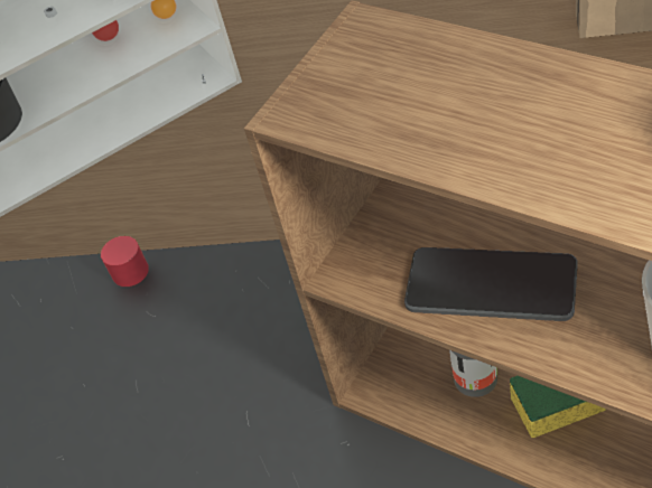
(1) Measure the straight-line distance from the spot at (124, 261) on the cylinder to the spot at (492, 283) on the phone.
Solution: 54.3 cm
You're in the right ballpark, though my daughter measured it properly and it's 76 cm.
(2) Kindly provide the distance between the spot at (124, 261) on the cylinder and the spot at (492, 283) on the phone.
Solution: 76 cm
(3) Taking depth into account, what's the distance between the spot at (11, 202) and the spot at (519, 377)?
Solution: 256.6 cm
